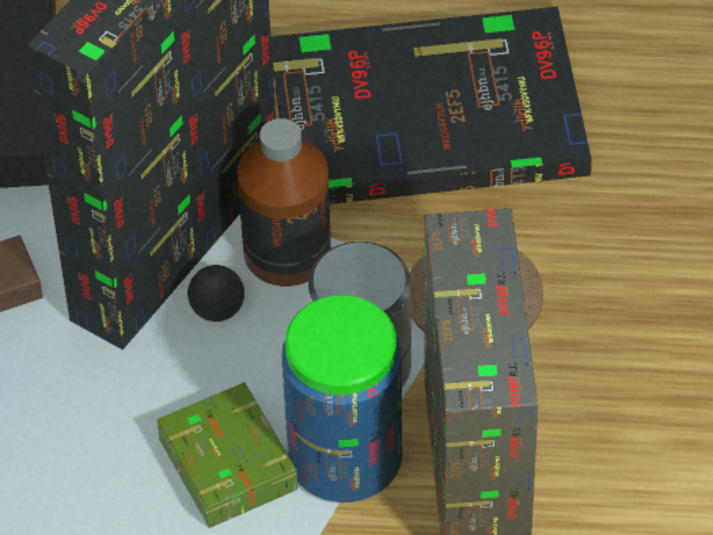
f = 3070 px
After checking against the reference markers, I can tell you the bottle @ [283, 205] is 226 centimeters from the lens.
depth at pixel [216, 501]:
219 centimeters
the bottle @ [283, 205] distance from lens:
226 centimeters
